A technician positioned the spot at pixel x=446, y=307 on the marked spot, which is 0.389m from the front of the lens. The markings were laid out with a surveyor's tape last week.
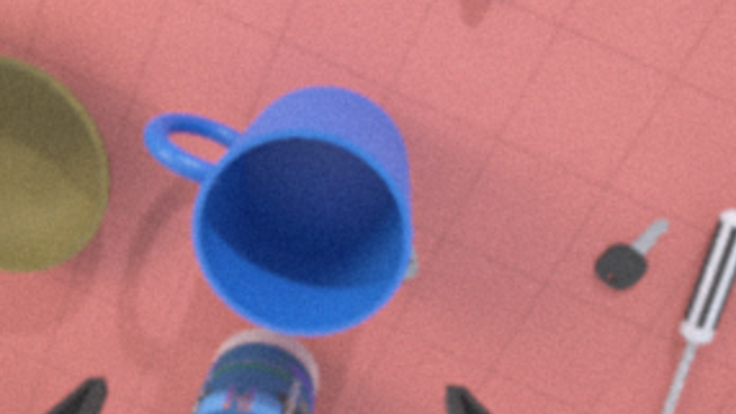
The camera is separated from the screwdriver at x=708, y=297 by 0.365m.
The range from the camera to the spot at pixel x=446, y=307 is 0.389m.
